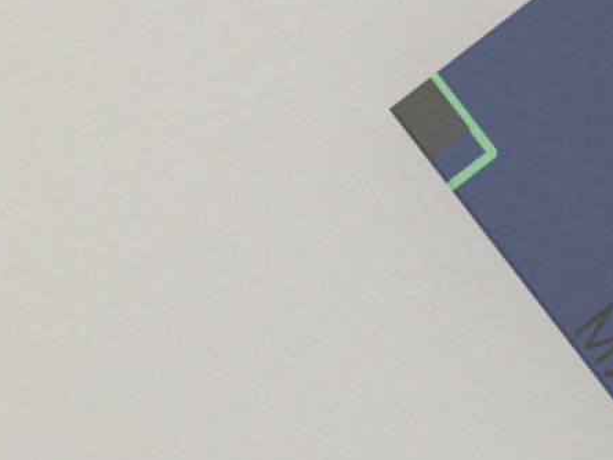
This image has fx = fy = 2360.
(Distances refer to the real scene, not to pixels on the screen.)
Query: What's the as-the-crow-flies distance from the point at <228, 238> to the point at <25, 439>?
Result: Approximately 5 centimeters.
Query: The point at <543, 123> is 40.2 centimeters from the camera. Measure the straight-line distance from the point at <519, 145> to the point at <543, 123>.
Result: Approximately 0.6 centimeters.
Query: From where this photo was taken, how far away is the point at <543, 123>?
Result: 40.2 centimeters.
